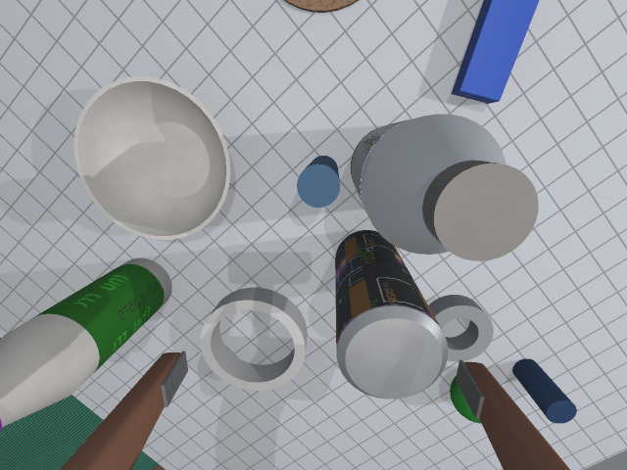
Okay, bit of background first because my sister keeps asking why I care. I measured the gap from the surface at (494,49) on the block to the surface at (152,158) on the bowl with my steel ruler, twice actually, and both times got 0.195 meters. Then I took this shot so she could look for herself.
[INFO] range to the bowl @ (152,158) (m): 0.191
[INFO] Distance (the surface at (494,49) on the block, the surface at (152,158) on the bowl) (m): 0.195
